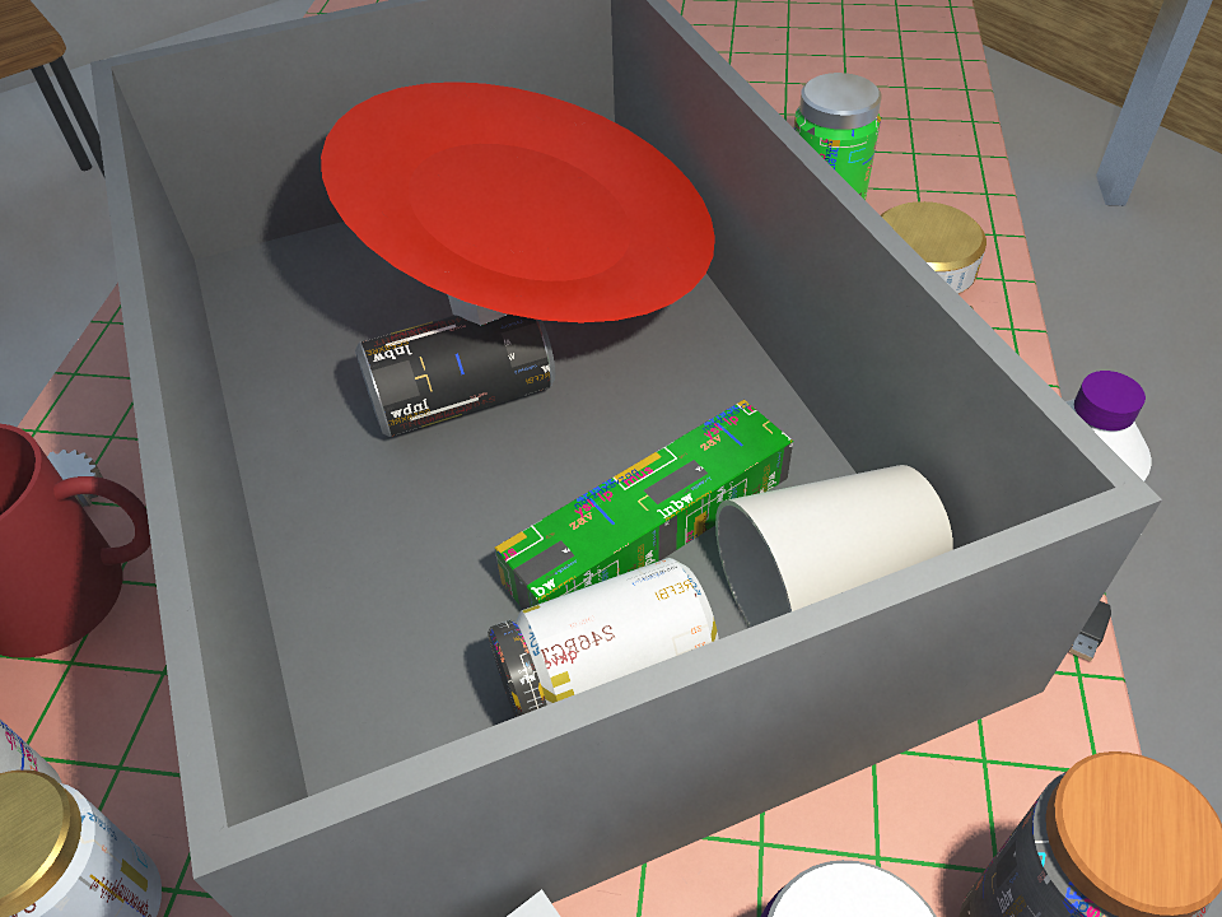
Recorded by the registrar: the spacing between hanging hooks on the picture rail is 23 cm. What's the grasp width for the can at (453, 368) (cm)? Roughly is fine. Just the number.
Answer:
6
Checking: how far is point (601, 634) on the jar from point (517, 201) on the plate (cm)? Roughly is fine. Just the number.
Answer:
32
